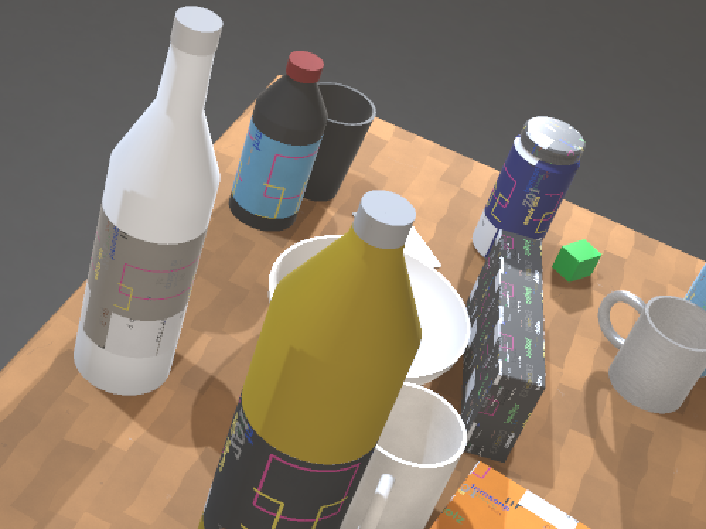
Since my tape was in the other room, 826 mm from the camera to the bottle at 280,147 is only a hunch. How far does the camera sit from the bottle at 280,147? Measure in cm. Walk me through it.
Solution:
Real span ≈ 16.7 cm
Edges: (255, 228), (309, 52)
Apparent span = √((309 − 255)² + (228 − 52)²) = 184 px
Focal length ≈ 1260 px
Distance = focal length × real span / apparent span = 1260 × 16.7 / 184 = 114.4 cm
